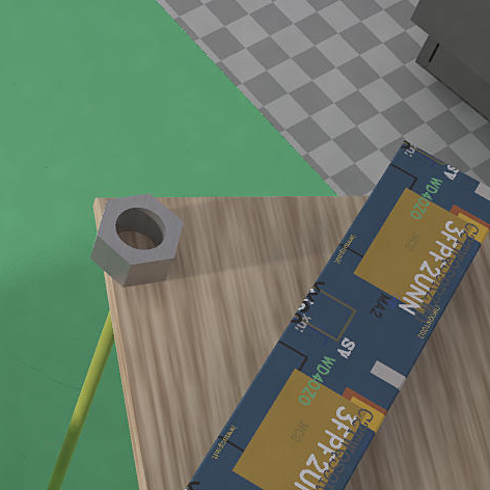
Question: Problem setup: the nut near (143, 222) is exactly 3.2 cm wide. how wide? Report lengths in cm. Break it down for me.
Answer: Actual size ~ 3.2 cm, as given
No estimate is needed, so the answer is 3.2 cm.
